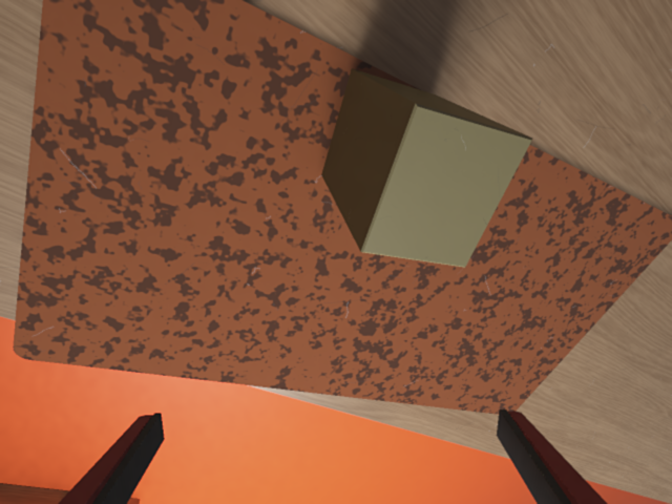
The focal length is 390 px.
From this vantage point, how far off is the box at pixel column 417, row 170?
152 millimetres
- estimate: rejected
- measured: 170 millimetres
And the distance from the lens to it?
170 millimetres
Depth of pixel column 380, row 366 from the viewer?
395 millimetres
